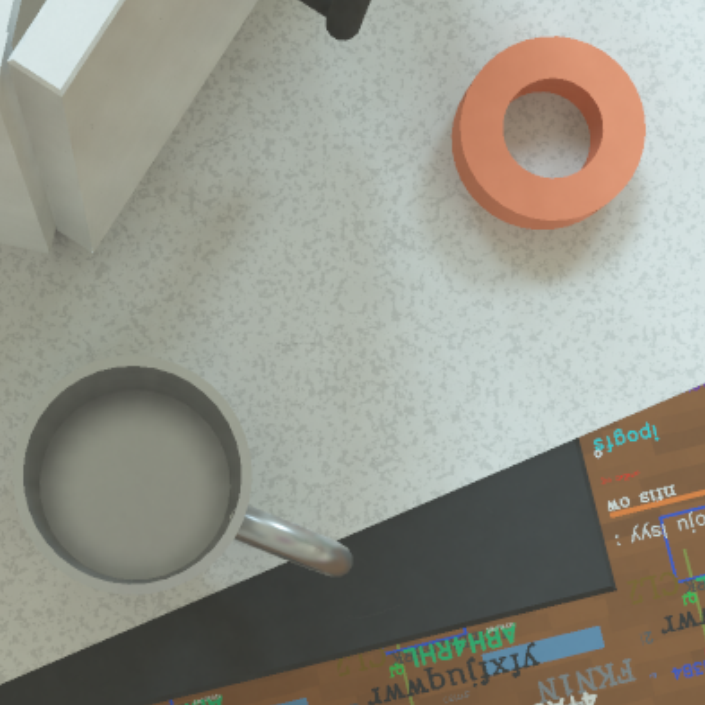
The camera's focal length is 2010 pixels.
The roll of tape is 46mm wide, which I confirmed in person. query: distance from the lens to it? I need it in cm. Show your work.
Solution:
Physical size: about 4.6 cm (as stated)
Endpoints: (478, 201), (617, 63)
Size in pixels = sqrt((617 - 478)^2 + (201 - 63)^2) = 196 px
Distance = focal length * physical size / size in pixels = 2010 * 4.6 / 196 = 47.2 cm
